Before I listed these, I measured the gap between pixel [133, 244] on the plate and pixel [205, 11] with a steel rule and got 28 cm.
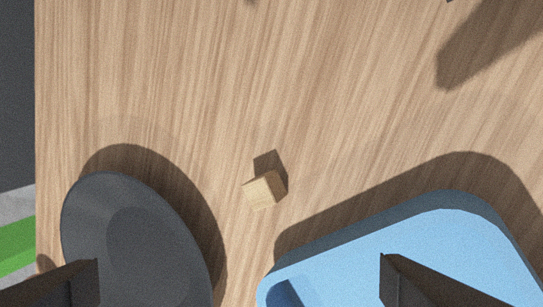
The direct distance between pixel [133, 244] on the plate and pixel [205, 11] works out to 28 cm.
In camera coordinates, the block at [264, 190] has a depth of 27.7 cm.
